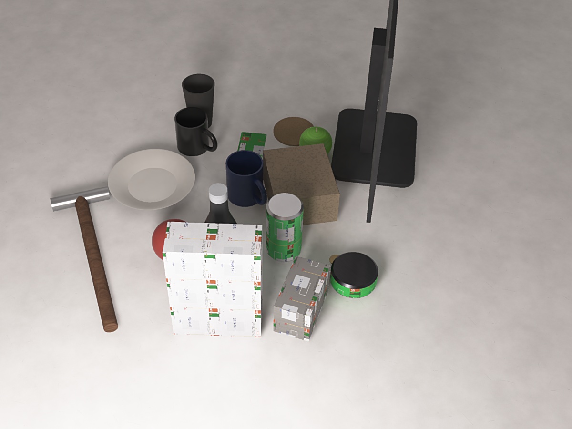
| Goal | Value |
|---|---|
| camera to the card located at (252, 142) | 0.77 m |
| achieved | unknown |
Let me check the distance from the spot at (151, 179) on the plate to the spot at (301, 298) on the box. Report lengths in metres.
0.46 m
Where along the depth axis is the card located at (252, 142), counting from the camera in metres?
1.79 m
